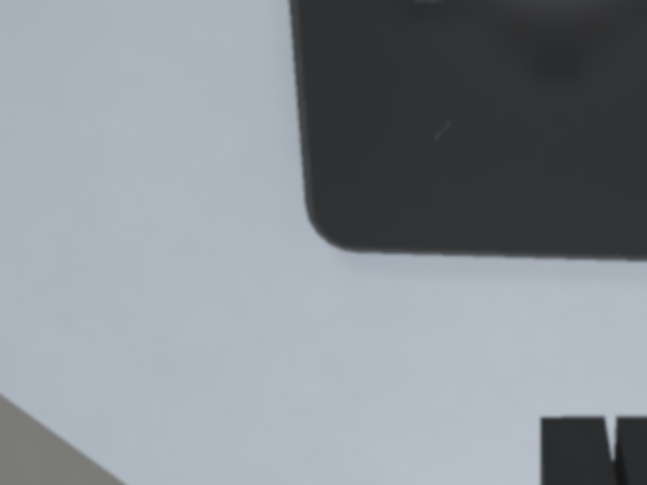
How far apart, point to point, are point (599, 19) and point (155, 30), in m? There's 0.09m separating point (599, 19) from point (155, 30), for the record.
0.09
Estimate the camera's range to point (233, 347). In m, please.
0.22
